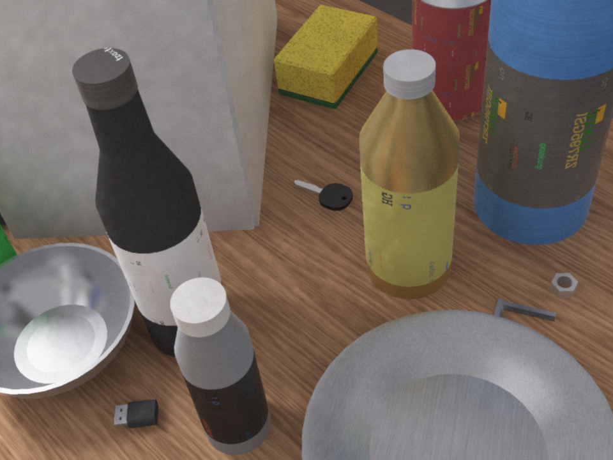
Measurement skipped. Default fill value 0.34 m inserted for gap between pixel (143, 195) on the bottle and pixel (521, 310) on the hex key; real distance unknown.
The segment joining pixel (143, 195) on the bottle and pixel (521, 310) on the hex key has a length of 0.275 m.
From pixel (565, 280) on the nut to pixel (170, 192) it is 0.293 m.
